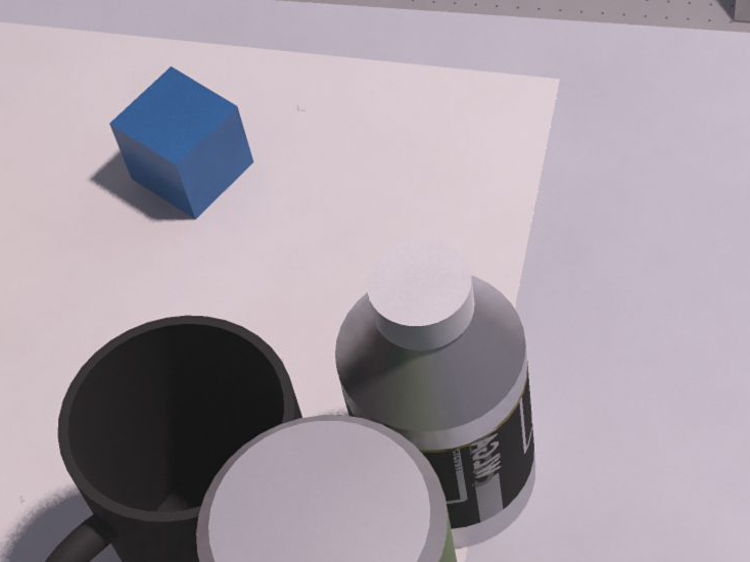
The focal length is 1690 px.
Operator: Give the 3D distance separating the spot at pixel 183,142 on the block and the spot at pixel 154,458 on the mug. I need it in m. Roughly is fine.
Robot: 0.13
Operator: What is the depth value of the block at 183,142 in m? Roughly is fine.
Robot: 0.62
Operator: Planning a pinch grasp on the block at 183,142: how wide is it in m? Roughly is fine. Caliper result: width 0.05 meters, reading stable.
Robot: 0.05
